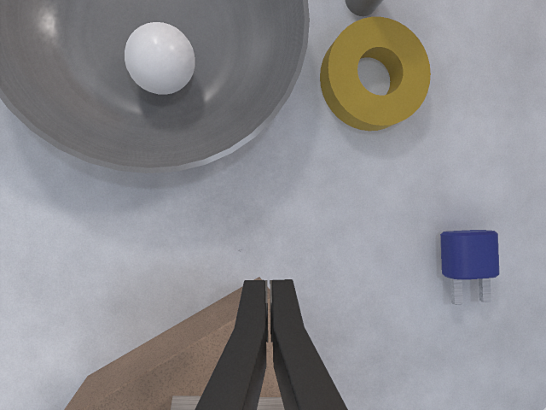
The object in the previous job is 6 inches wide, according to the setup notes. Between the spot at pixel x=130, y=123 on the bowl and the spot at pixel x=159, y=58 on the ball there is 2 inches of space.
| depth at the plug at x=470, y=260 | 11 inches. |
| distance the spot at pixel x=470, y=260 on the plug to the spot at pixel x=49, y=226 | 11 inches. |
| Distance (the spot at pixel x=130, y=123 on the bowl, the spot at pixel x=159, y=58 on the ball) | 2 inches. |
